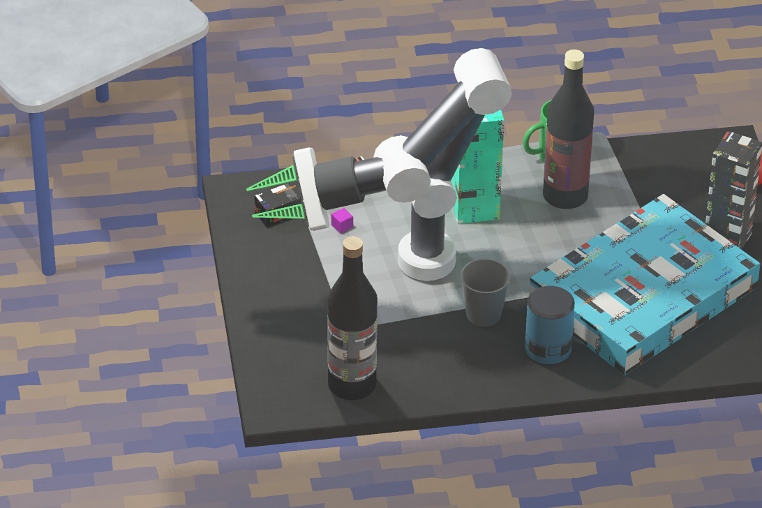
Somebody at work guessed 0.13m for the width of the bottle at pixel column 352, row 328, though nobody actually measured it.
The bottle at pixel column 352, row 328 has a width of 0.07m.
